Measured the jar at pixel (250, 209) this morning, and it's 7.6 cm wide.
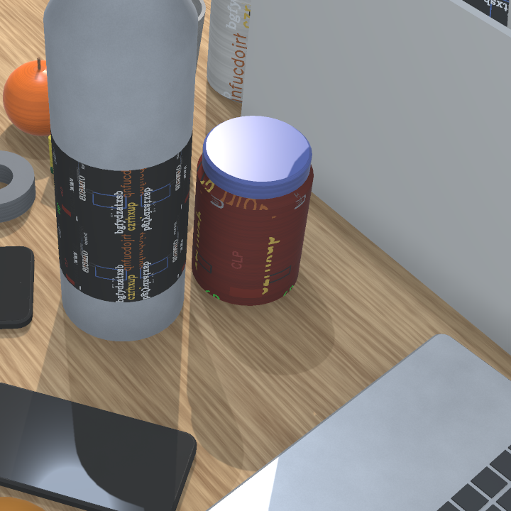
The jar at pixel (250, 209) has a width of 7.6 cm.
